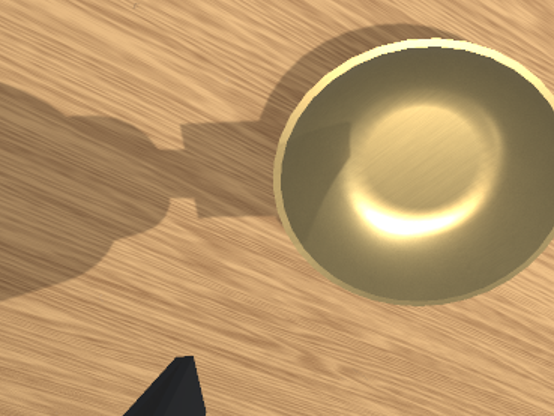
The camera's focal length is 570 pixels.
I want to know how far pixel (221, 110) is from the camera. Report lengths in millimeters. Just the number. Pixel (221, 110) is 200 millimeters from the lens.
200
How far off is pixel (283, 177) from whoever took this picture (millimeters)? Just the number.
184
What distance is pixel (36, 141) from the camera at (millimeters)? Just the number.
216
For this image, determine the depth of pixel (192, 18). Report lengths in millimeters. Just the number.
185
